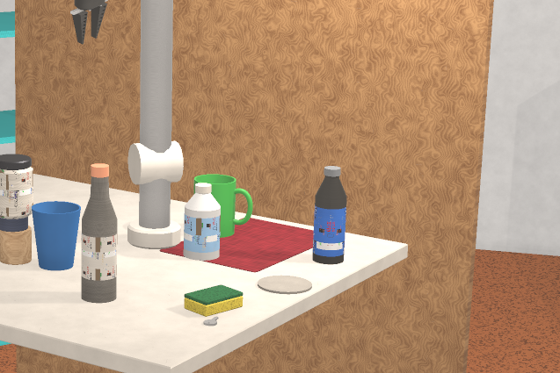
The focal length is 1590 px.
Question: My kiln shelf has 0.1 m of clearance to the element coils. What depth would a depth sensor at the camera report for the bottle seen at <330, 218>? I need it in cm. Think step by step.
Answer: Real size ≈ 18.1 cm
Edge pixels: (327, 264), (332, 166)
Size in pixels = √((332 - 327)² + (264 - 166)²) = 98 px
Depth = focal length × real size / size in pixels = 1590 × 18.1 / 98 = 293.7 cm
